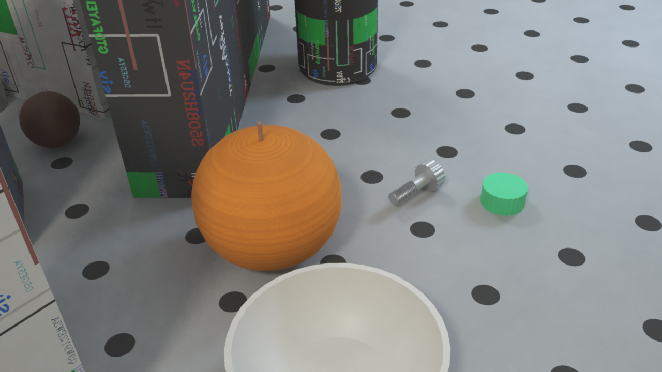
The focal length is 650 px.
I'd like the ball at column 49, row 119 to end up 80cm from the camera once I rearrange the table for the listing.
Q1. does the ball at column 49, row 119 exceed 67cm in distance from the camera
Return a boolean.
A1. False

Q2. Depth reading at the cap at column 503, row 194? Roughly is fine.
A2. 39cm

